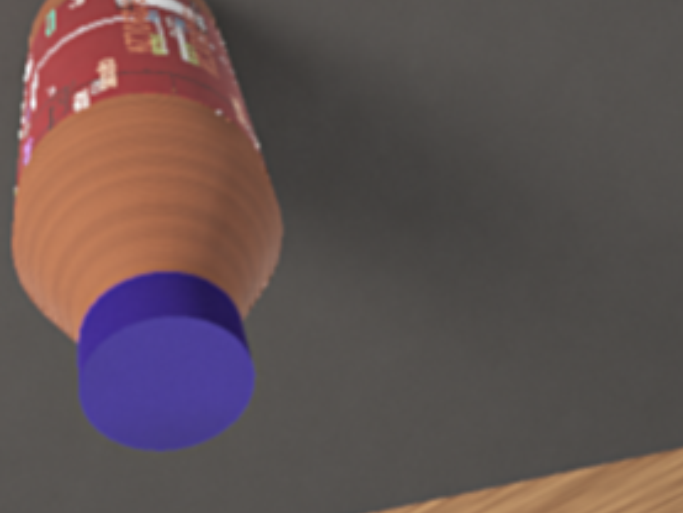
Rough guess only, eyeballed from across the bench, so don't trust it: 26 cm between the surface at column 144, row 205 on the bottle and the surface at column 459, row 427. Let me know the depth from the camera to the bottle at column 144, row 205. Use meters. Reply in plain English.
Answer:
Depth: 0.178 m.
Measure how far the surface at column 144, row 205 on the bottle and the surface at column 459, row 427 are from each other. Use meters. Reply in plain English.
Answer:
Approximately 0.251 m.
